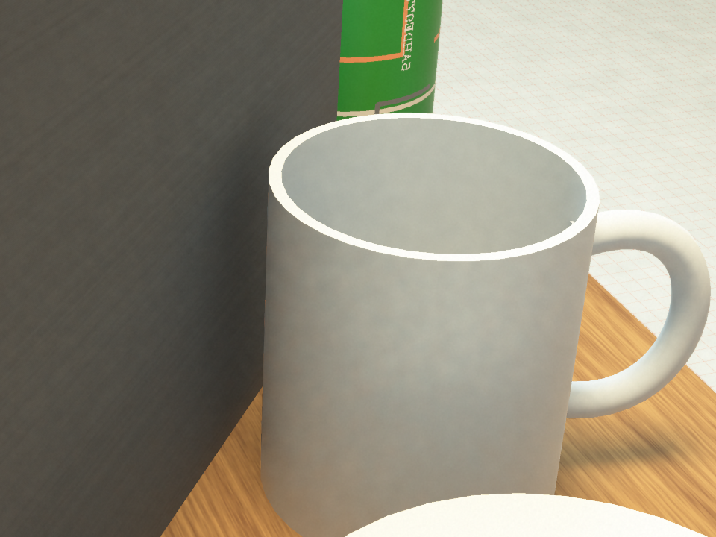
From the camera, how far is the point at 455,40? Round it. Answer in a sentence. The point at 455,40 sits 283 centimetres from the camera.
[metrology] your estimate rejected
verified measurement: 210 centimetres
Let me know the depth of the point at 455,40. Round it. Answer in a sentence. The point at 455,40 is at a depth of 210 centimetres.
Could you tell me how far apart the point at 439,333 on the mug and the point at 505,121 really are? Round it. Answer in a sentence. In the real scene, the point at 439,333 on the mug and the point at 505,121 are separated by 164 centimetres, point to point.
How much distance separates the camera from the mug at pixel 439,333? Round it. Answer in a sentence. The mug at pixel 439,333 sits 24 centimetres from the camera.
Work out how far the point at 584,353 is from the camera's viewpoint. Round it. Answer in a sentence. Relative to the camera, the point at 584,353 sits at a depth of 33 centimetres.
